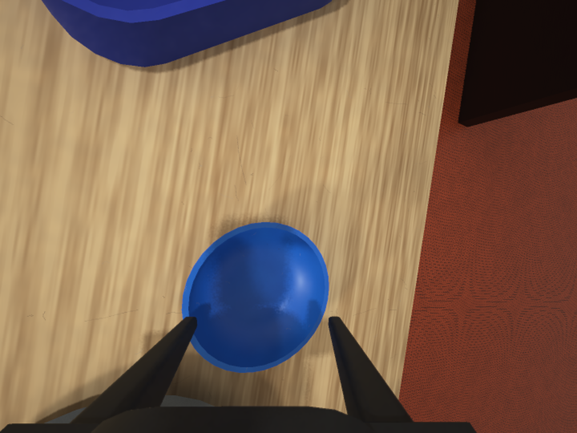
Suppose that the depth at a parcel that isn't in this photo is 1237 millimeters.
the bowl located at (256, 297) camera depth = 154 millimeters
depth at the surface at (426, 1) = 202 millimeters
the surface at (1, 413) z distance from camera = 112 millimeters
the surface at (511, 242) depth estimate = 1502 millimeters
